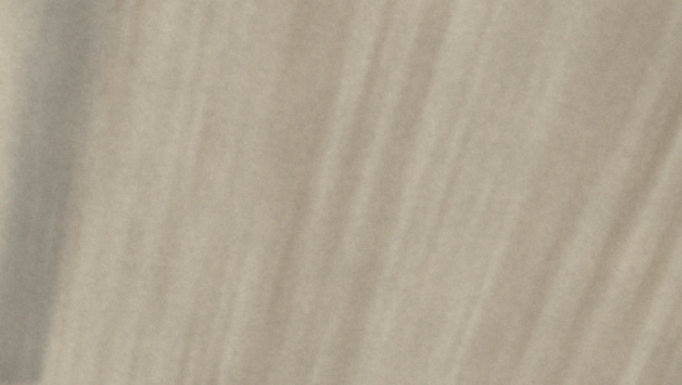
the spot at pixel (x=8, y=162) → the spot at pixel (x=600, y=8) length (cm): 6.4
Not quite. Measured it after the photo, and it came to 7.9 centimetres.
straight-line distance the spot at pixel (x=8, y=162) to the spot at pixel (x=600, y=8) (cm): 7.9
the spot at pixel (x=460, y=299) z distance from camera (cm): 13.6
